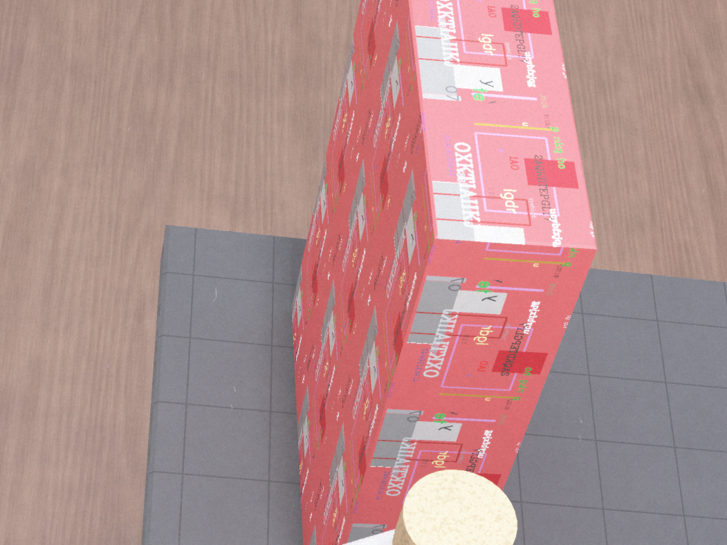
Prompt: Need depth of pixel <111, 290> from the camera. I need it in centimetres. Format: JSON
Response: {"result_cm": 214.3}

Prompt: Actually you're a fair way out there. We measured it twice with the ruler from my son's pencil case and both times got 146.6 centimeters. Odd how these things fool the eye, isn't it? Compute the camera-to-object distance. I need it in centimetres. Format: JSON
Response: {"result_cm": 146.6}

